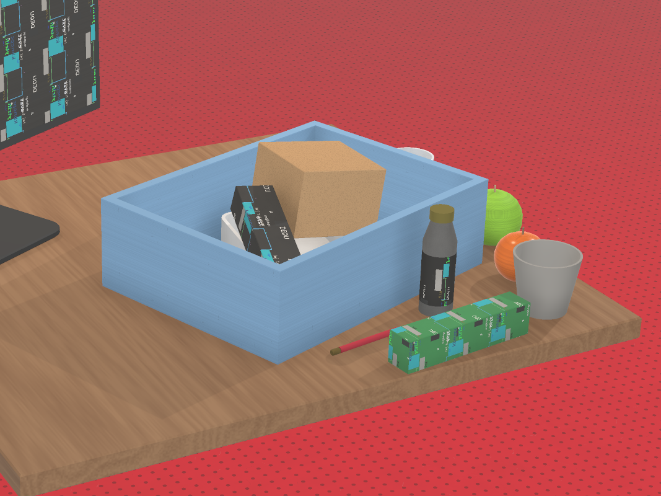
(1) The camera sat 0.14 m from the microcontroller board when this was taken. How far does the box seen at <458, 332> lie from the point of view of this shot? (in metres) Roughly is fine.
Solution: 2.1
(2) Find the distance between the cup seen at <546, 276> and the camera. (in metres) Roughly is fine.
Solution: 2.2
